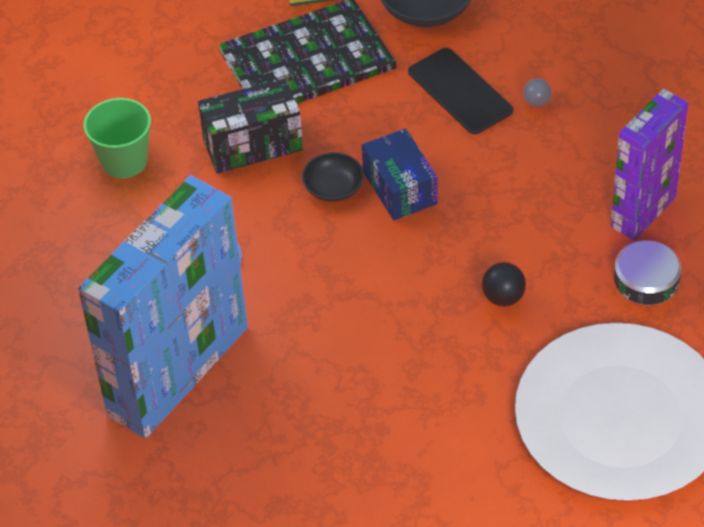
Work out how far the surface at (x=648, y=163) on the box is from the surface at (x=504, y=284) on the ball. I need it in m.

0.24

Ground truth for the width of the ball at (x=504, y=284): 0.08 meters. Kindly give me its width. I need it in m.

0.08

